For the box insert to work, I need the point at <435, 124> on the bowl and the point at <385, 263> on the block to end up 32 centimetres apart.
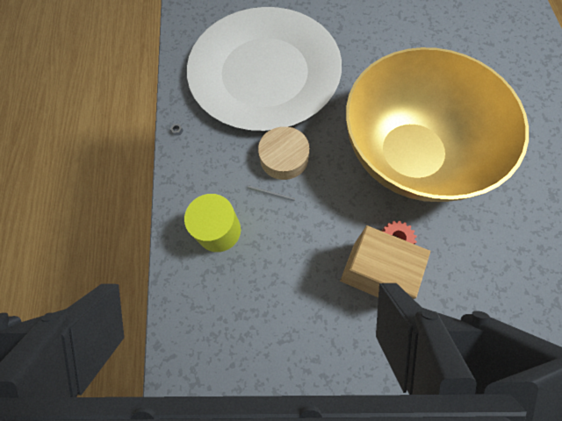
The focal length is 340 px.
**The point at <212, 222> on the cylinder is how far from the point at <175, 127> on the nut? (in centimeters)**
16.4 centimeters.

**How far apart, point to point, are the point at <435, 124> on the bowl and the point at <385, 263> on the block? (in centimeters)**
21.7 centimeters.

